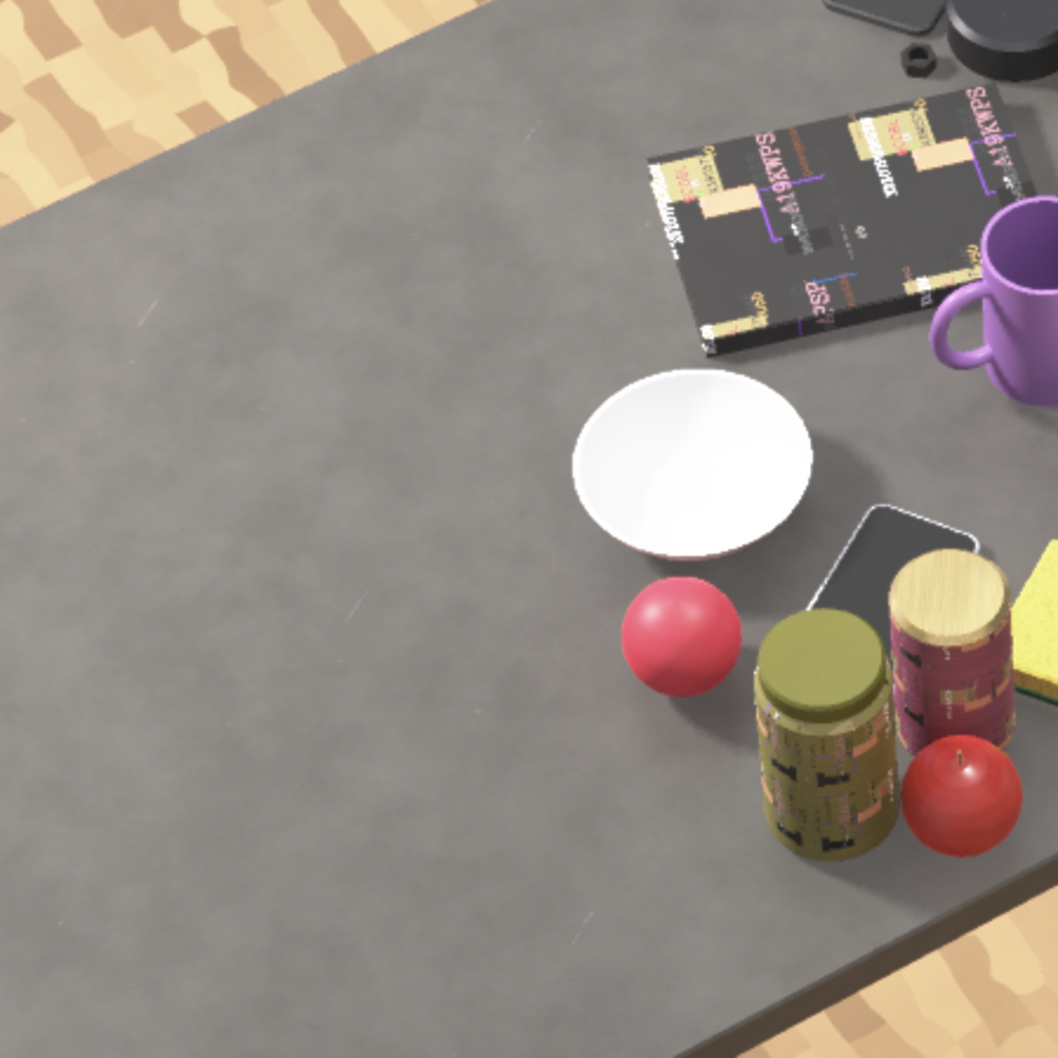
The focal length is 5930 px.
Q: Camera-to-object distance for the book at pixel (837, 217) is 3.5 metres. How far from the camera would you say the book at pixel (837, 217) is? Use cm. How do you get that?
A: Depth = 350.0 cm, as given
Answer: 350.0 cm
